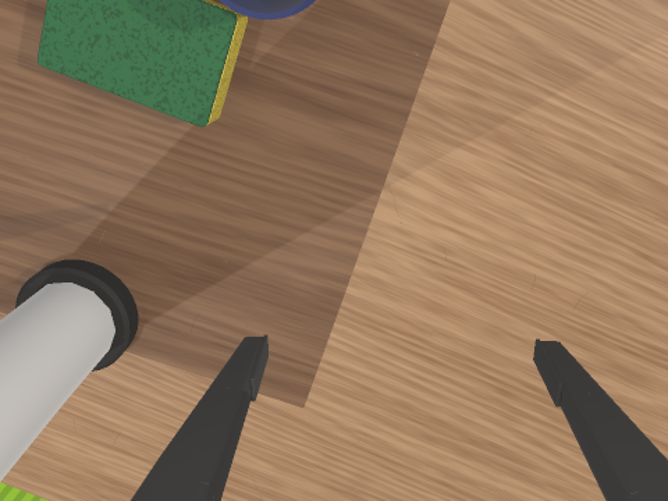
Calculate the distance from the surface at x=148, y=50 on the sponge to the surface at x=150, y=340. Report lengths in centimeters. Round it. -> 23 centimetres.
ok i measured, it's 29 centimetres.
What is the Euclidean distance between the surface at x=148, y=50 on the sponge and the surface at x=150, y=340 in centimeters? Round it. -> 29 centimetres.
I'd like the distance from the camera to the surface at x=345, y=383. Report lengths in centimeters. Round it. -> 62 centimetres.
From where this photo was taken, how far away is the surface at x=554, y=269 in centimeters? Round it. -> 56 centimetres.
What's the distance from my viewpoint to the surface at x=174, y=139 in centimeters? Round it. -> 55 centimetres.
